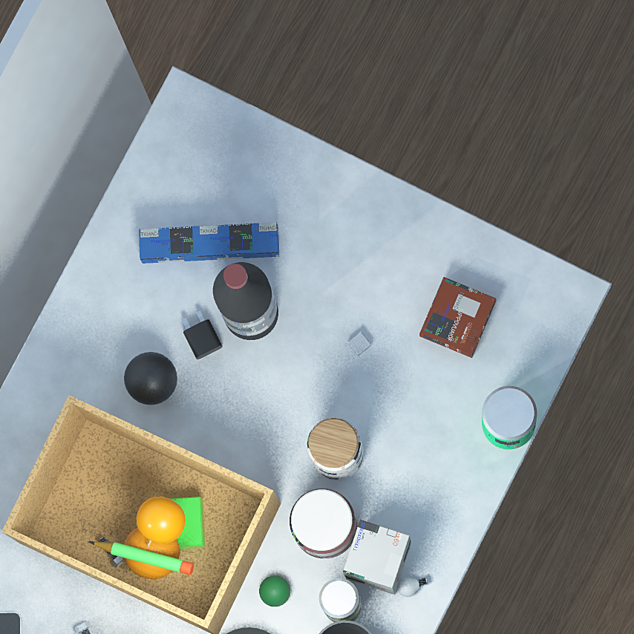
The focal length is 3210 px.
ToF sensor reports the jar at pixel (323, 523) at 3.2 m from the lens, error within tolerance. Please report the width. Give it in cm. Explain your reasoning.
Distance ~ 320.0 cm (your figure)
Edges: (294, 538), (351, 509)
Apparent size = sqrt((351 - 294)**2 + (538 - 509)**2) = 64 px
Real size = distance * apparent size / focal length = 320.0 * 64 / 3210 = 6.4 cm
